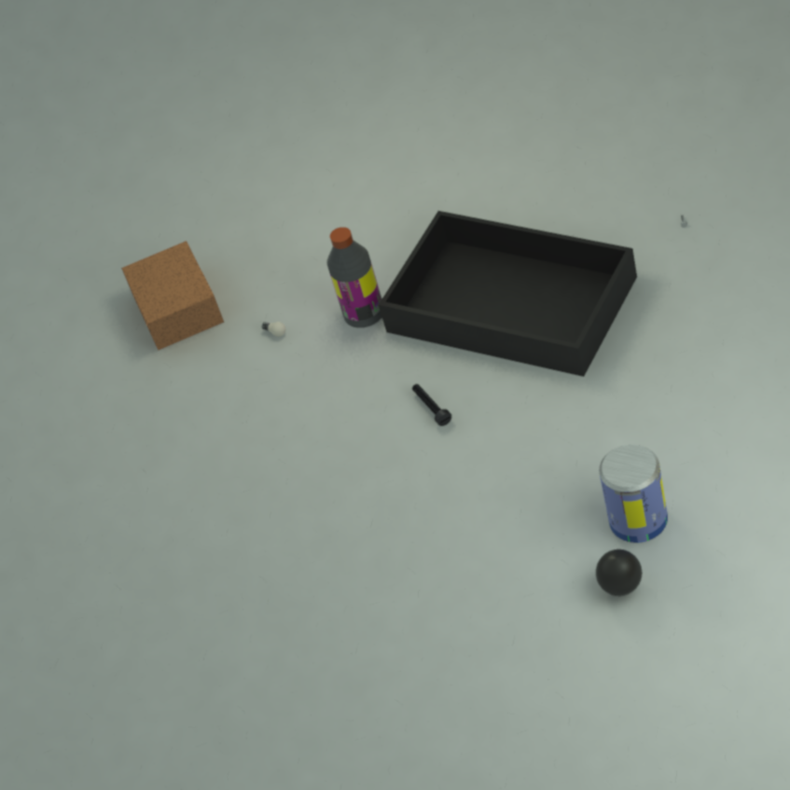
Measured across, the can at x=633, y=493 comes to 0.07 m.
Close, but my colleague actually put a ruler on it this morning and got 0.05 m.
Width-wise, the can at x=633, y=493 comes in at 0.05 m.
